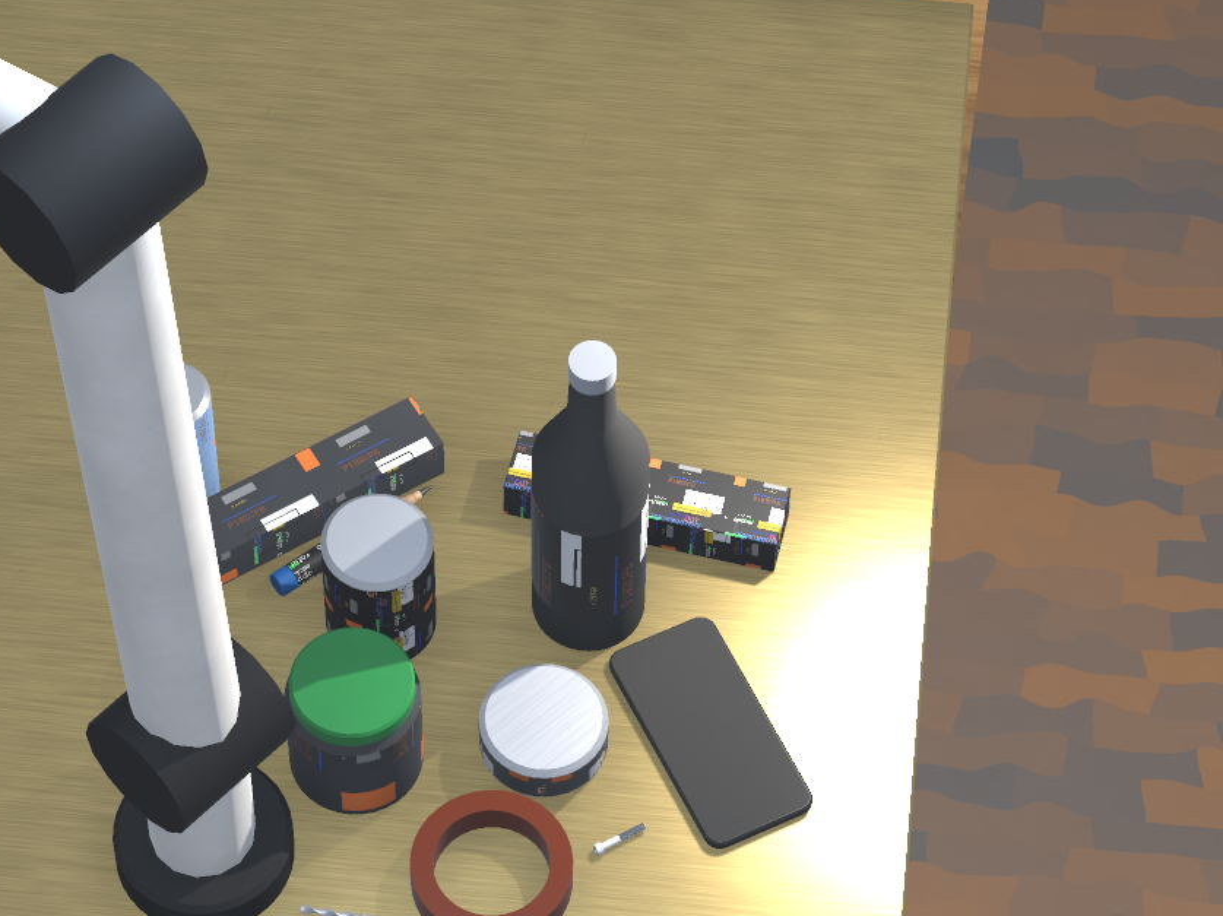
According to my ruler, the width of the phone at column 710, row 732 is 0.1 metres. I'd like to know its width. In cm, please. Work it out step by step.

Real size = 10.0 cm (from the question)
Answer: 10.0 cm
